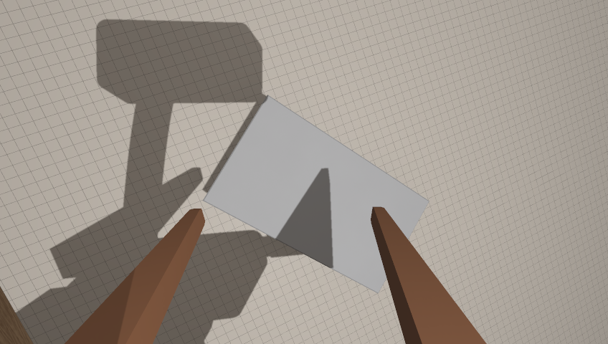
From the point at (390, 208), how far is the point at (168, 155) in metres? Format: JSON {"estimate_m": 0.18}
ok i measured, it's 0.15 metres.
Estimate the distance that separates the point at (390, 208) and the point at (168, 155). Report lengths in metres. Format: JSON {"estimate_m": 0.15}
